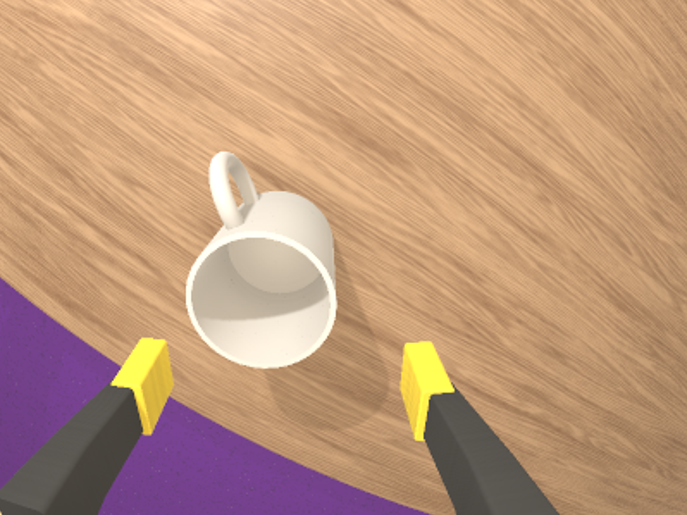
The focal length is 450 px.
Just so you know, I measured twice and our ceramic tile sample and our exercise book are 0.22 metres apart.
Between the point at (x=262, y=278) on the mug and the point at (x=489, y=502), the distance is 0.245 metres.
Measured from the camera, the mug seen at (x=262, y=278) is 0.309 metres away.
